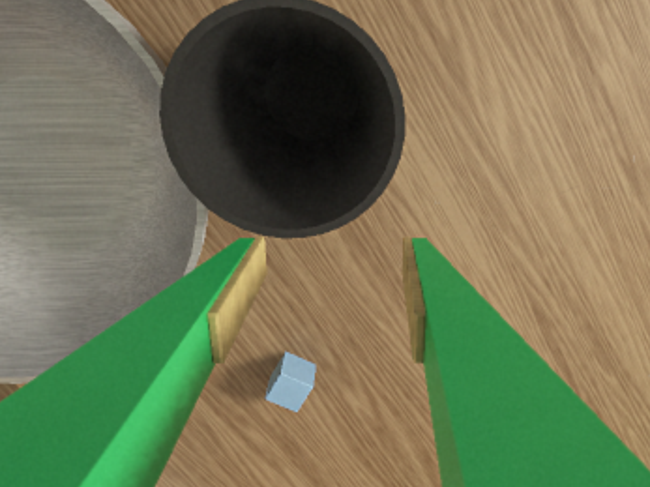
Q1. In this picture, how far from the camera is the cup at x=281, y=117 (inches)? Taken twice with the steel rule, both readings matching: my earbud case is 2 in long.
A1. 8.8

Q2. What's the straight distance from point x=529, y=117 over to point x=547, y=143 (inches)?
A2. 0.7

